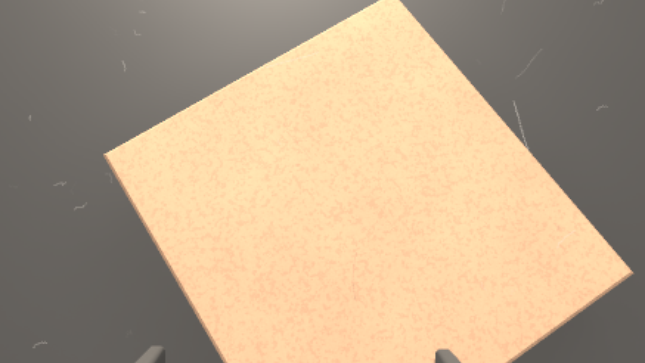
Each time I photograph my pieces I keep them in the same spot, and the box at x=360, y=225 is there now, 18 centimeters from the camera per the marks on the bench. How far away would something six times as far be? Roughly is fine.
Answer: 108 centimeters
